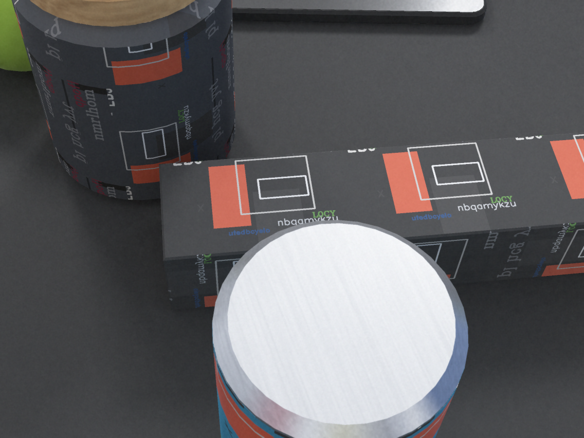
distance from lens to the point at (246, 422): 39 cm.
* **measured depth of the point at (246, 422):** 39 cm
